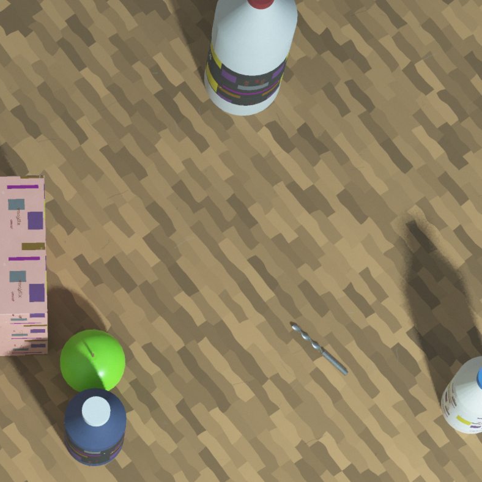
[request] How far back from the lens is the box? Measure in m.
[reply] approx. 2.95m
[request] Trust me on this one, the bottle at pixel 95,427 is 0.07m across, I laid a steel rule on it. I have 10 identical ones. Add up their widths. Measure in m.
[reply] 0.7m
